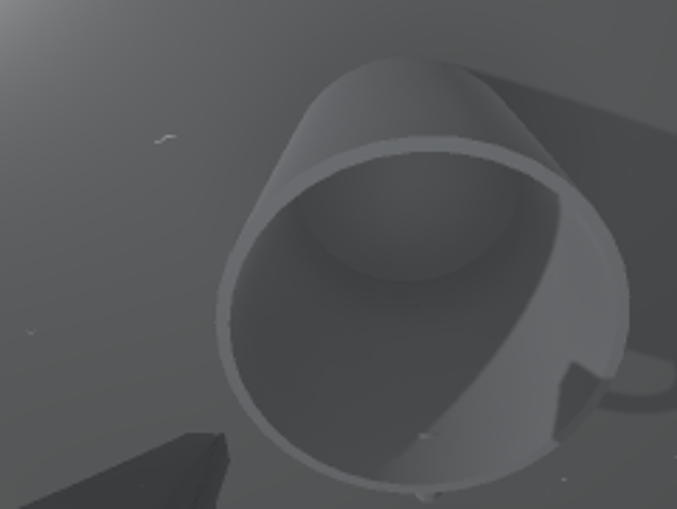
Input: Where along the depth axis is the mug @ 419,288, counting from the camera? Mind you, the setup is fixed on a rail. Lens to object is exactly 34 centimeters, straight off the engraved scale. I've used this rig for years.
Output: 34 centimeters.
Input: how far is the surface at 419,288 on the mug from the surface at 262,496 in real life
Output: 20 centimeters.
